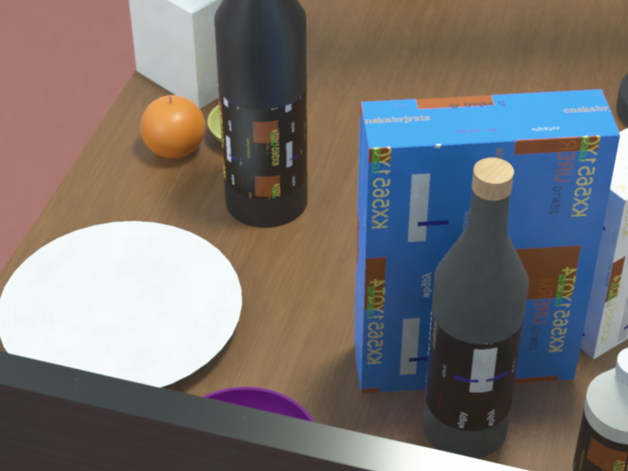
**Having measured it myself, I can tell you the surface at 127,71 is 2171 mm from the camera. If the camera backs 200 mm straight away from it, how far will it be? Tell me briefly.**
It works out to 2371 mm.

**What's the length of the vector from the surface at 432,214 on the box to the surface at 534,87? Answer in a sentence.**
The segment joining the surface at 432,214 on the box and the surface at 534,87 has a length of 440 mm.

